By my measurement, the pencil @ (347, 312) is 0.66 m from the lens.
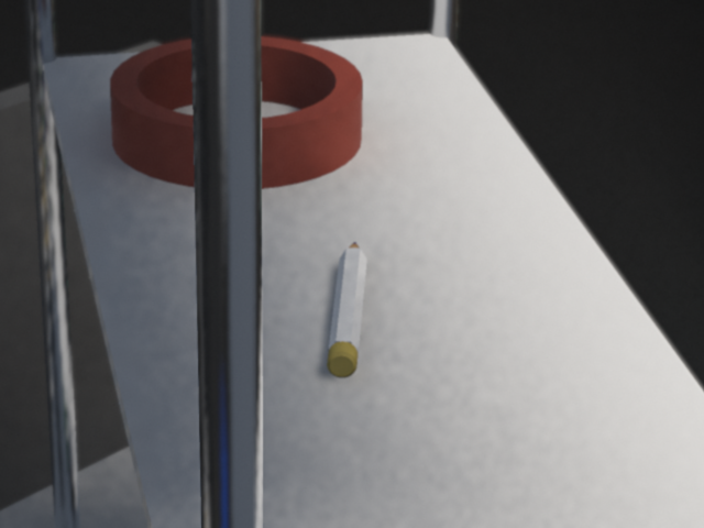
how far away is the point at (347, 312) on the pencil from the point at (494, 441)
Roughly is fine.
I get 0.08 m.
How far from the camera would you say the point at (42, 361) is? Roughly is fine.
1.22 m from the camera.
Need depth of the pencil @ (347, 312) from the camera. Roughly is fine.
No need to estimate: it's 0.66 m.
